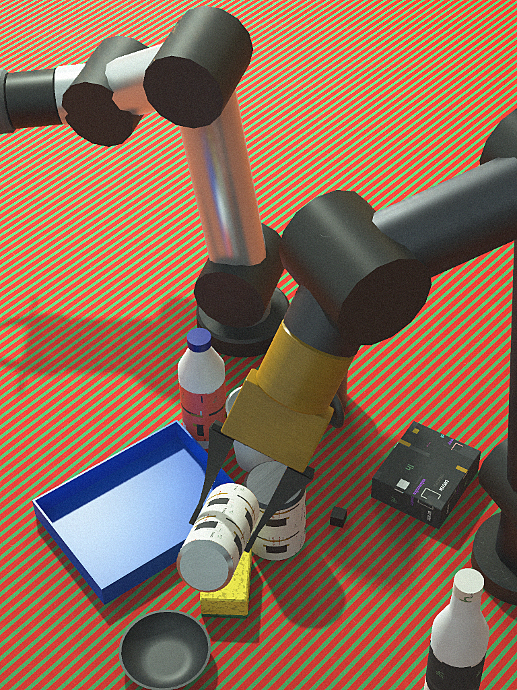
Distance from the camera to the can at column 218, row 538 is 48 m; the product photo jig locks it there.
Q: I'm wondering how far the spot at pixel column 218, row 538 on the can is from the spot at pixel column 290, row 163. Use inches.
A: 42.4in
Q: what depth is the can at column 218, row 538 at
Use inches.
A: I think there's been a mix-up: it looks like 48in, not 48 m.
